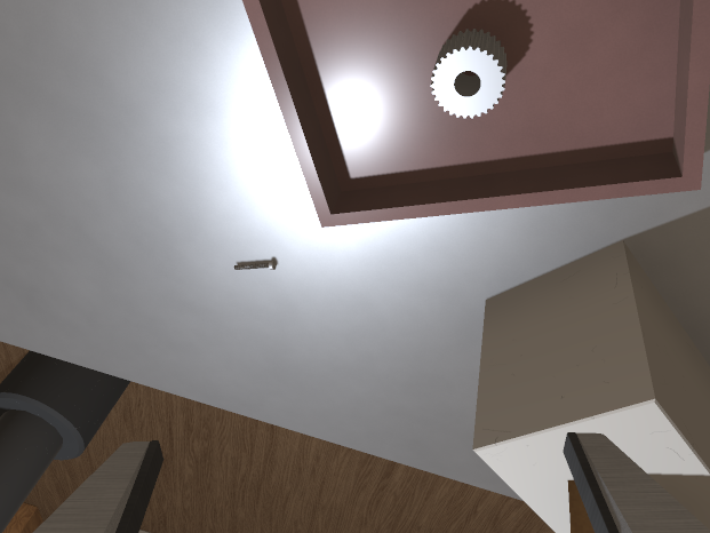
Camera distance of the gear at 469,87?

24.1 centimeters

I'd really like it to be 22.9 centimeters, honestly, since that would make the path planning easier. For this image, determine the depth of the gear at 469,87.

24.1 centimeters

